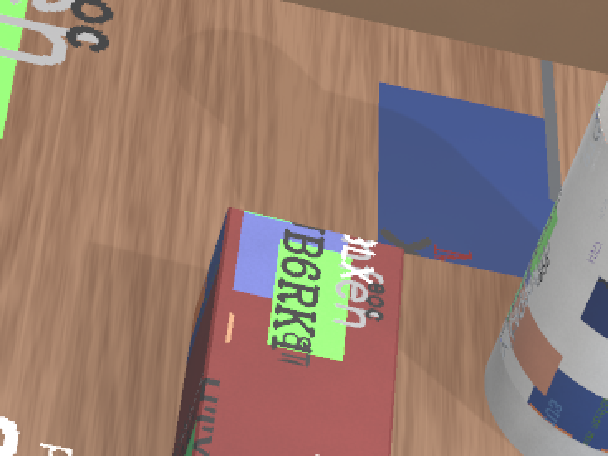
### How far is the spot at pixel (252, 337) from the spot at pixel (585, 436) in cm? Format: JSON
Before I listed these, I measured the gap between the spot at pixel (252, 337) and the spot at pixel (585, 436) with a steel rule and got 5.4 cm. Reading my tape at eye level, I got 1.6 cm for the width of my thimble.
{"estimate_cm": 5.4}

